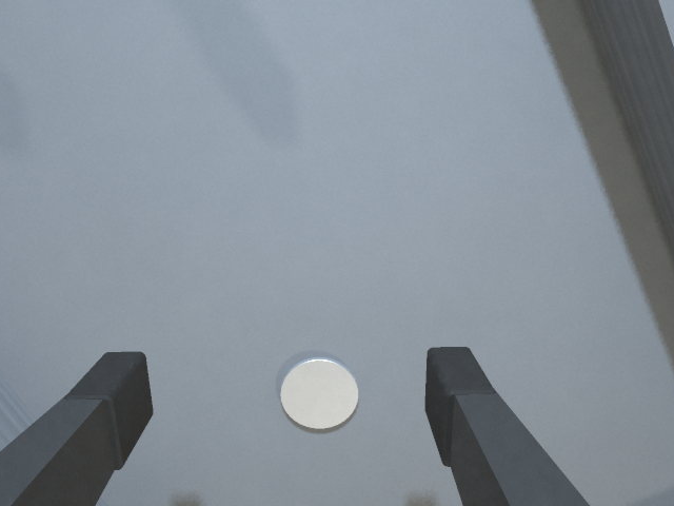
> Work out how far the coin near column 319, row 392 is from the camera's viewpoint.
Roughly 0.155 m from the viewpoint.
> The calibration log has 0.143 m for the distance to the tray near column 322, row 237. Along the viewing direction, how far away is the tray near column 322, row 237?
From what you told me, 0.143 m.
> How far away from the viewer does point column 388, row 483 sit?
0.168 m from the camera.
